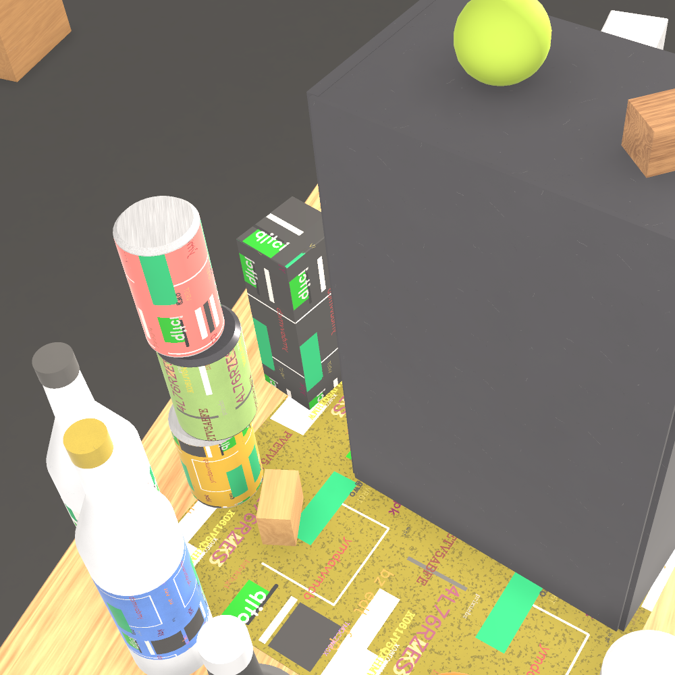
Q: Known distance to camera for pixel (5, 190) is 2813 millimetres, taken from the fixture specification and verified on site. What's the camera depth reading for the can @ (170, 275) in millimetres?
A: 774 mm.
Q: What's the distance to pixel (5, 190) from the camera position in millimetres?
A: 2813 mm.
